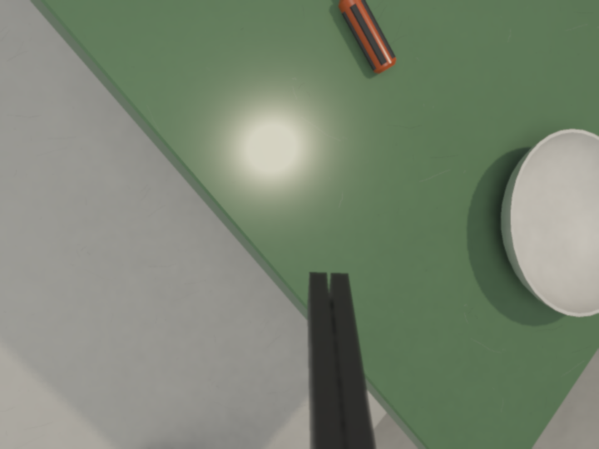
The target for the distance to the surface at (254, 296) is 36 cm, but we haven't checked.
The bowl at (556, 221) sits 51 cm from the camera.
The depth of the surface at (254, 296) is 113 cm.
